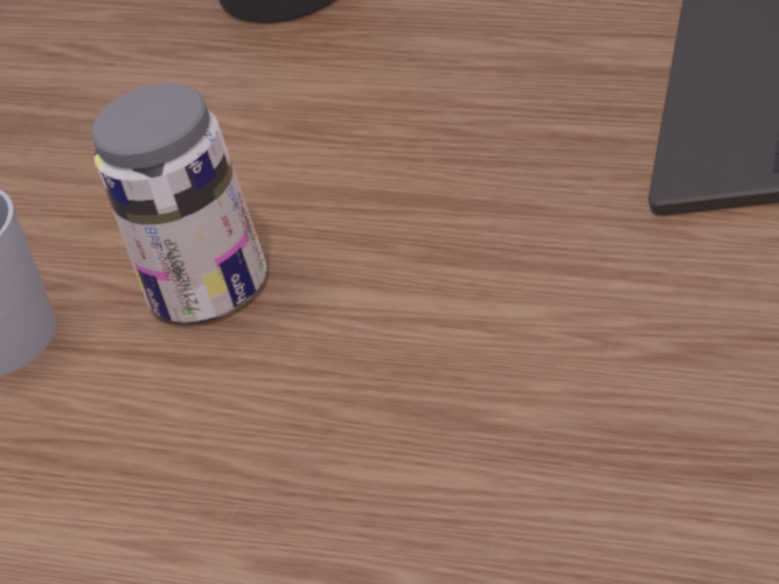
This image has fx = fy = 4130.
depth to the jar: 2.65 m
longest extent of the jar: 0.16 m
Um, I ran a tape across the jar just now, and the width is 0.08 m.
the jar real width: 0.08 m
